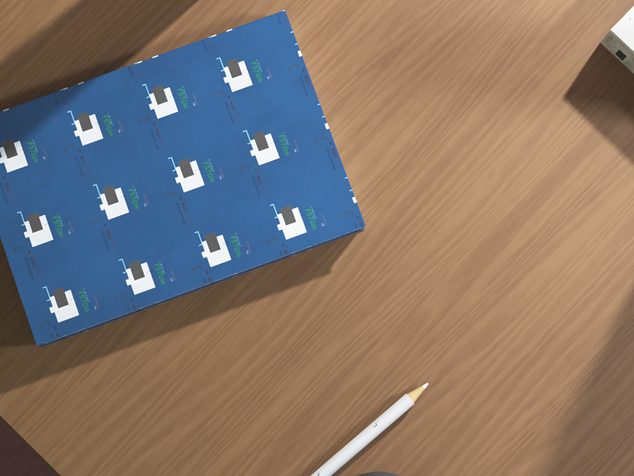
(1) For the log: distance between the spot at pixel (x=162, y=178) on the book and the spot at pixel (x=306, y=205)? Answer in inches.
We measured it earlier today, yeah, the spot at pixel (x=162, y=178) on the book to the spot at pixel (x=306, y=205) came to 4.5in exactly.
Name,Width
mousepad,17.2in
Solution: 4.5in.
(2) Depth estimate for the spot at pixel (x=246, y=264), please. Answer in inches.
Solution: 35.4in.
